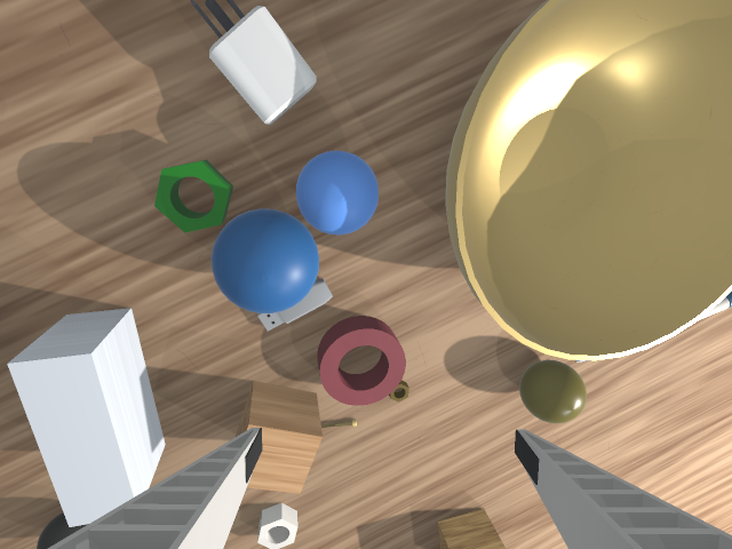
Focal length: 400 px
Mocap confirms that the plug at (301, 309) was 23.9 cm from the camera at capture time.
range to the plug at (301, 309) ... 23.9 cm.
